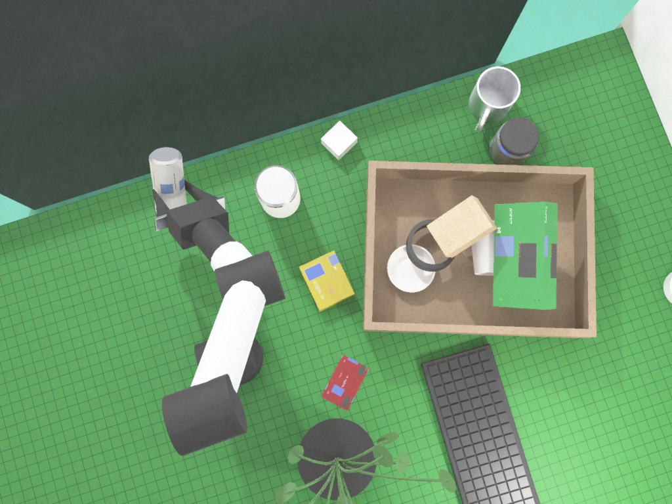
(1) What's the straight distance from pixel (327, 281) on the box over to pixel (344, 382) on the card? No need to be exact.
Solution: 7 in.
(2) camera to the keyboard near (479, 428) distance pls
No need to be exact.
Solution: 51 in.
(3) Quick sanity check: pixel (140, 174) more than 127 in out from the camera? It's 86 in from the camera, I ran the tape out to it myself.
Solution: No.
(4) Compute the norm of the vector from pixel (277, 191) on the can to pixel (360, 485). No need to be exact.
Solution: 20 in.
